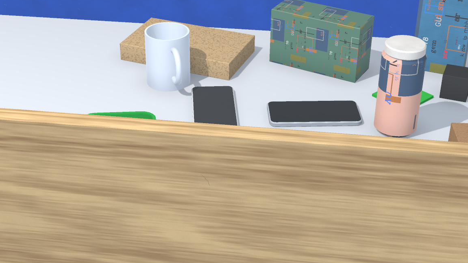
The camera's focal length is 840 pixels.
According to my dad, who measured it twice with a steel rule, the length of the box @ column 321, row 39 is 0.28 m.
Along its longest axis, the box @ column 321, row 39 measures 0.28 m.
